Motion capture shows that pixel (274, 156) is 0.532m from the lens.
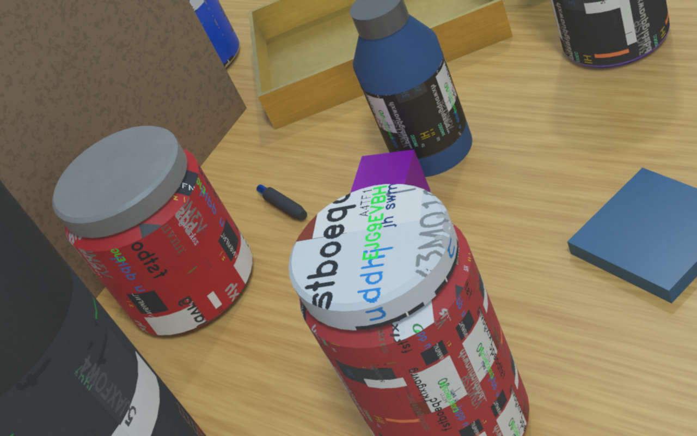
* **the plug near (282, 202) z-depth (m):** 0.488
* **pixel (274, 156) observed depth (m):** 0.532
